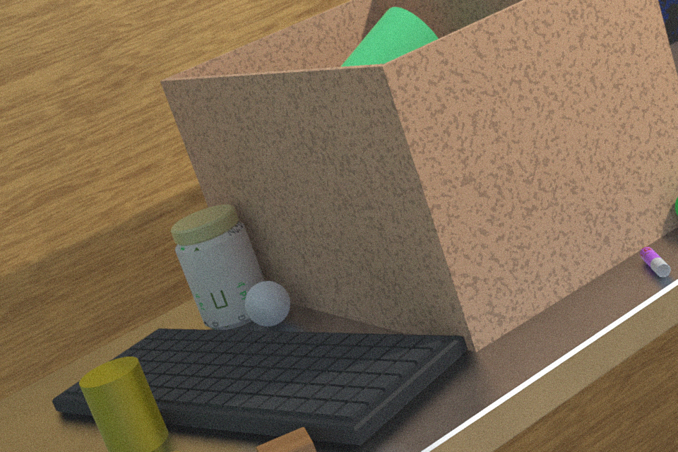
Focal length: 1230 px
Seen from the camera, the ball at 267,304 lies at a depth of 106.1 centimeters.
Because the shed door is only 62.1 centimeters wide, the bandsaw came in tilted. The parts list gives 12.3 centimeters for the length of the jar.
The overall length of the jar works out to 12.3 centimeters.
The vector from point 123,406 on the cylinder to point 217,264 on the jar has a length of 23.9 centimeters.
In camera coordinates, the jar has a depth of 119.6 centimeters.
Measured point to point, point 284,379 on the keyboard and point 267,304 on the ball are 17.1 centimeters apart.
